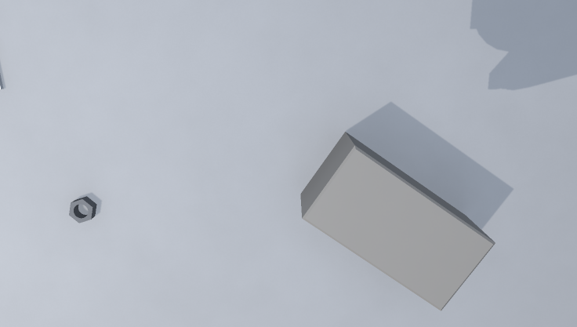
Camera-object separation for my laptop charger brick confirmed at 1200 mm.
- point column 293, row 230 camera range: 315 mm
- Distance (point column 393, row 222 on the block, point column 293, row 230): 73 mm
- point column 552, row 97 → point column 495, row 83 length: 34 mm
